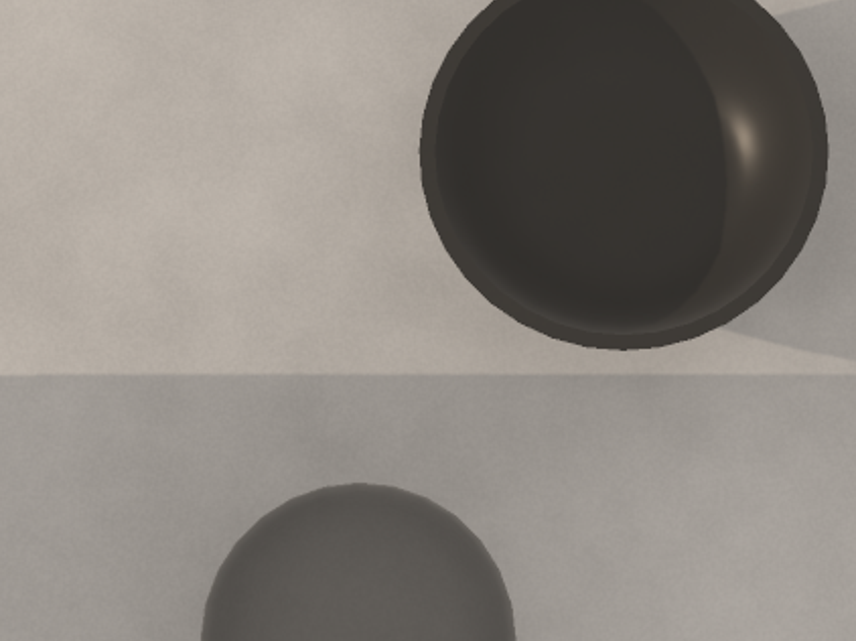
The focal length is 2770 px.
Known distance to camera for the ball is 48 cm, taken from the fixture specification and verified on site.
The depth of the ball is 48 cm.
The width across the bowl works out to 8 cm.
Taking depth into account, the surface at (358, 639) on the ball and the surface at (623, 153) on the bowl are 12 cm apart.
